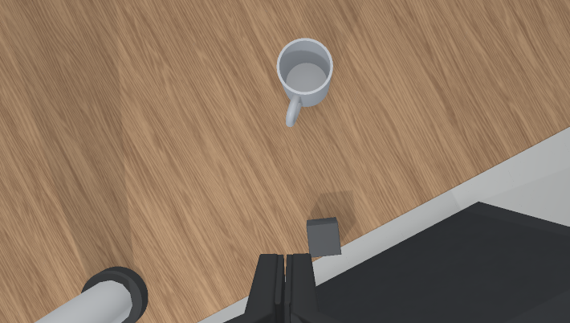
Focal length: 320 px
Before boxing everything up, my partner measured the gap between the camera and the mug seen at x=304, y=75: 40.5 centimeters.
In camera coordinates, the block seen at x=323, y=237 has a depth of 37.2 centimeters.
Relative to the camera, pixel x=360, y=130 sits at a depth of 40.3 centimeters.
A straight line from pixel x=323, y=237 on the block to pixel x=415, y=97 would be 21.2 centimeters long.
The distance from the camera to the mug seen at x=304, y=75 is 40.5 centimeters.
